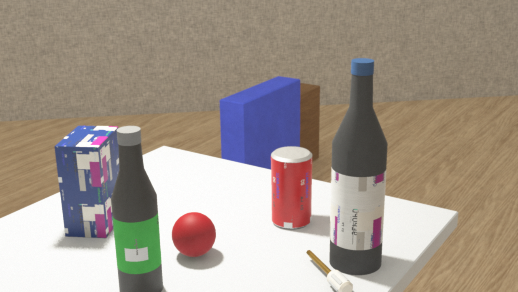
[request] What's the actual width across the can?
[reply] Around 6.5 cm, I'd say.
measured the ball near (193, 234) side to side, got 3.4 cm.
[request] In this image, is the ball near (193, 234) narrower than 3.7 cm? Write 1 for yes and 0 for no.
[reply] 1
